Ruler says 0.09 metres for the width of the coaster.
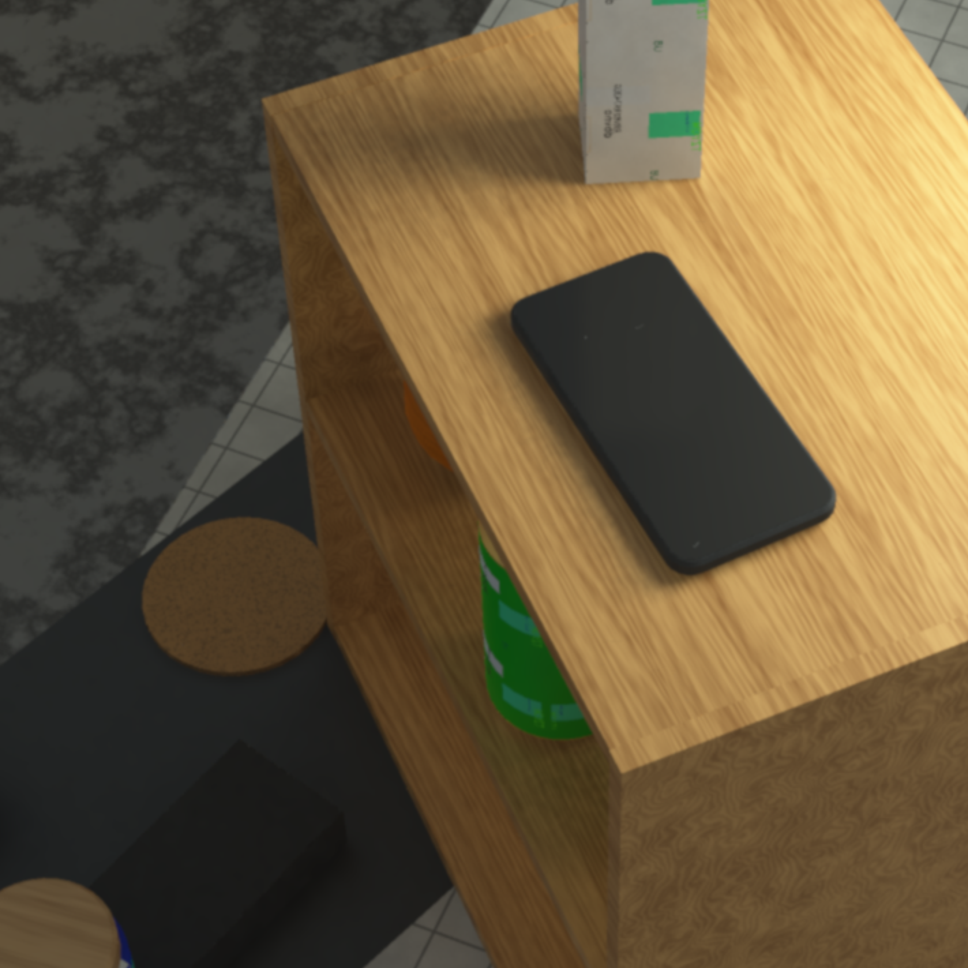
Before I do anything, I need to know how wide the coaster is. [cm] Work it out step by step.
True size ≈ 9.0 cm (given)
There's nothing to calculate: the width is 9.0 cm.
